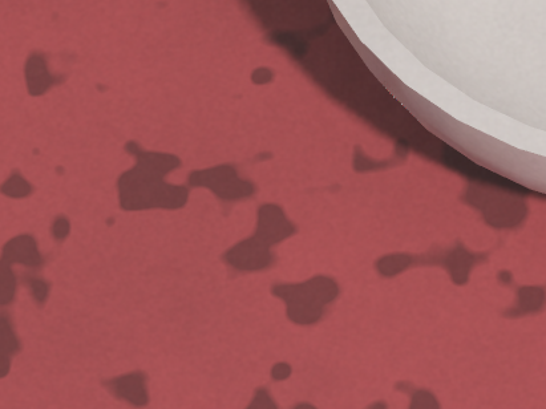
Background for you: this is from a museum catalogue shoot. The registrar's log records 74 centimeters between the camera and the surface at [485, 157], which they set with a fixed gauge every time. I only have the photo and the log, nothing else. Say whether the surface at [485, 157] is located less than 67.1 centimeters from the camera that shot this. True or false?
False.
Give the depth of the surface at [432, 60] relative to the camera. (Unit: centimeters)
About 76.3 centimeters.
